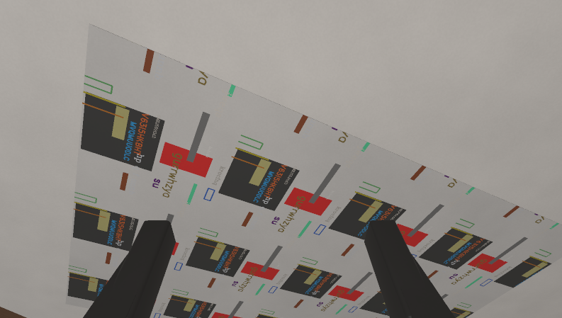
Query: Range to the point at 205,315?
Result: Approximately 0.224 metres.
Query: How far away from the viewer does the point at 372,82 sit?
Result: Approximately 0.123 metres.
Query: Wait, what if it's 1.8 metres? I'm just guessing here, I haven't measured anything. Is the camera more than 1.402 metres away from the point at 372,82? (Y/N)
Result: N.
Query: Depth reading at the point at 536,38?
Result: Approximately 0.115 metres.
